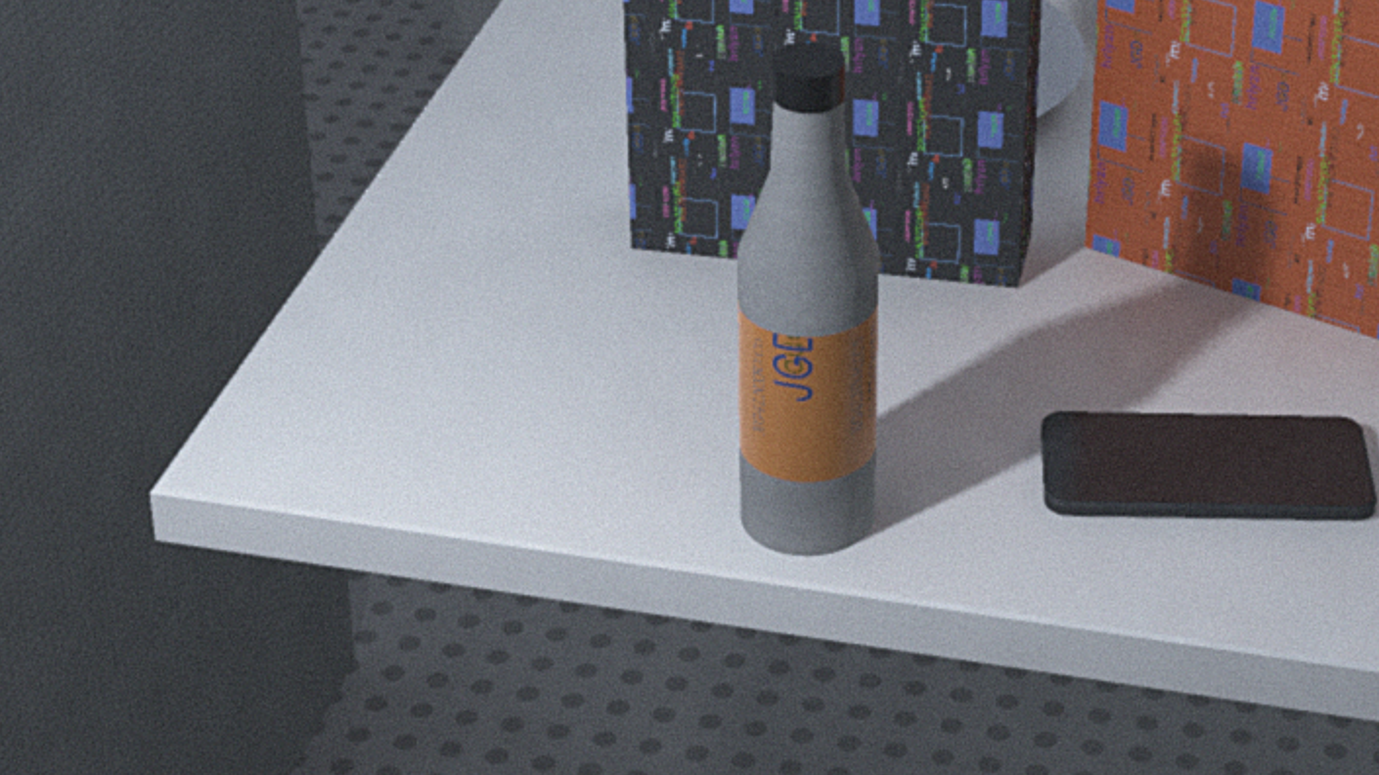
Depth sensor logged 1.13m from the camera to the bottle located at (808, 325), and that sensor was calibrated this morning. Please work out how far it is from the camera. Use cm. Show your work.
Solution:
Depth ≈ 113.0 cm (your figure)
Answer: 113.0 cm
